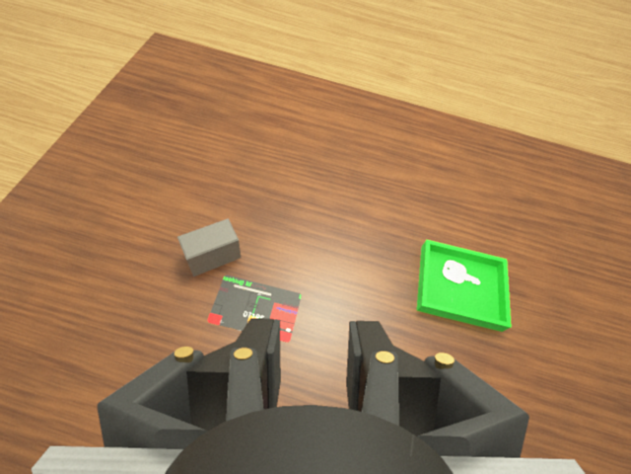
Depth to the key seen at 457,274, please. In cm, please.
42.7
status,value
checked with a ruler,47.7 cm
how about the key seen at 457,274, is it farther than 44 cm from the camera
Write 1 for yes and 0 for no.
1
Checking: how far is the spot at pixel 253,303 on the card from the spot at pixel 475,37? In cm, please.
253.3
